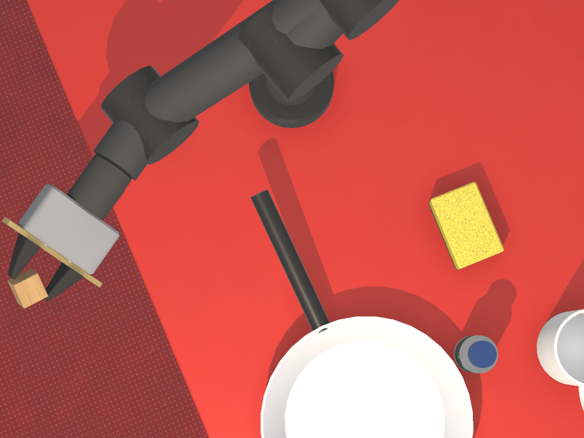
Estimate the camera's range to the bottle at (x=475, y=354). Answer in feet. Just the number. 4.4
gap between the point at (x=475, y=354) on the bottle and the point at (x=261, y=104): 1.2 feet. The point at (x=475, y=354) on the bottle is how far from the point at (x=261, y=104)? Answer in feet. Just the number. 1.2
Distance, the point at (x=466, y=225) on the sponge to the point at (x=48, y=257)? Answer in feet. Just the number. 3
